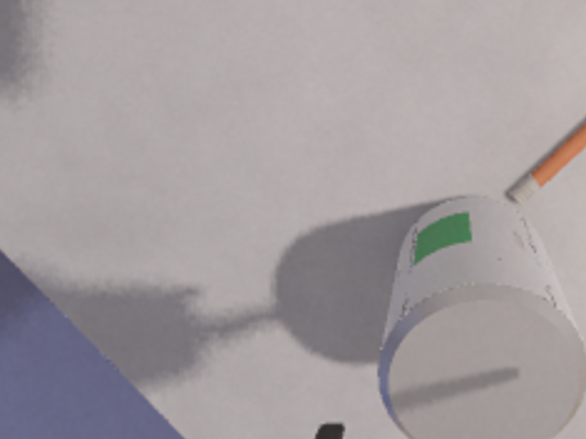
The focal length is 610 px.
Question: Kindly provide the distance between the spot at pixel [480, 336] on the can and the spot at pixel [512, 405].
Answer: 3 cm

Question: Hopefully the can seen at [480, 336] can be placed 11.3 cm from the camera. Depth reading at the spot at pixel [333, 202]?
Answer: 30.4 cm

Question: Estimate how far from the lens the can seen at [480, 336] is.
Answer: 19 cm

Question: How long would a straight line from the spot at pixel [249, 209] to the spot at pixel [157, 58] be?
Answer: 7.6 cm

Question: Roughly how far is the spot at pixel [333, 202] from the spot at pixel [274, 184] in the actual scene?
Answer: 2.9 cm

